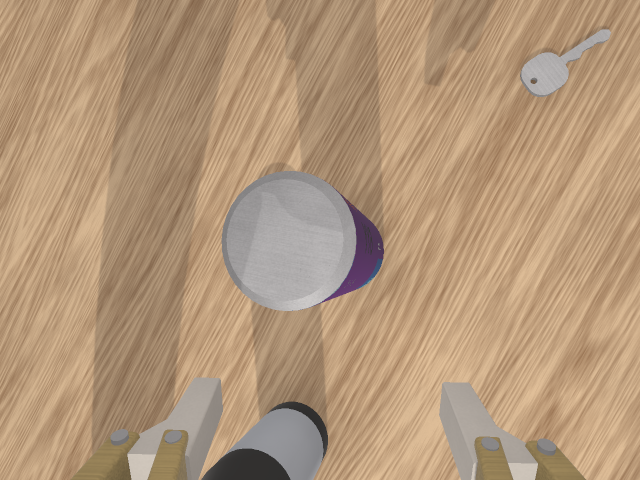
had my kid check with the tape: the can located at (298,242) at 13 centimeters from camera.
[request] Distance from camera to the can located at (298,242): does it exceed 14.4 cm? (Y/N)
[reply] N
